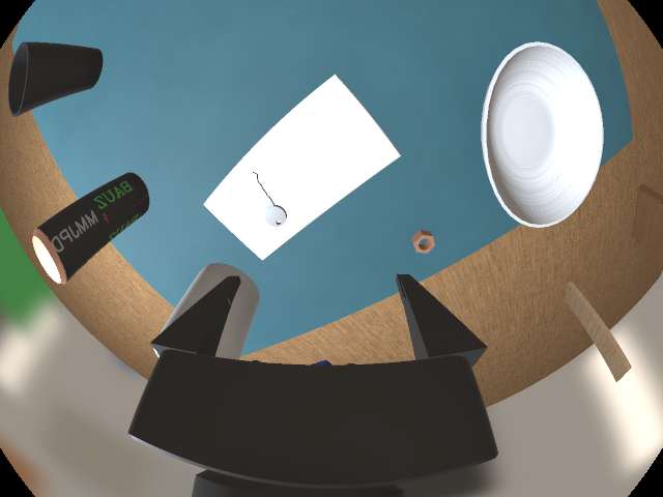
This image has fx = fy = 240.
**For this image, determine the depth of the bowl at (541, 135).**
About 15cm.

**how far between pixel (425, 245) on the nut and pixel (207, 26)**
About 28.6cm.

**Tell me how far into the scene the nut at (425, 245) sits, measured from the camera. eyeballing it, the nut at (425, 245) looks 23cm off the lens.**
About 22.2cm.

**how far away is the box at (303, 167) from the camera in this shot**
About 16.9cm.

